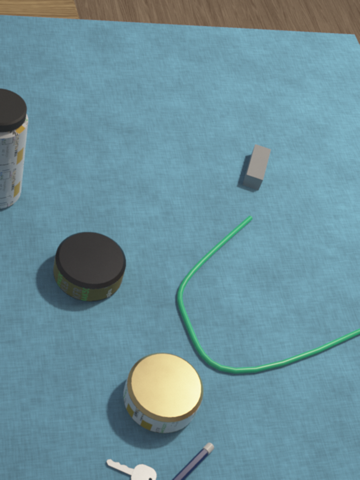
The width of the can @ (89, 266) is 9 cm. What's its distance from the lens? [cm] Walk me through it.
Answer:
Physical span ≈ 9.0 cm, as given
Edges: (55, 258), (123, 275)
Span in pixels = √((123 − 55)² + (275 − 258)²) = 70 px
Focal length ≈ 830 px
Distance from the camera = focal length × physical span ÷ span in pixels = 830 × 9.0 ÷ 70 = 106.7 cm
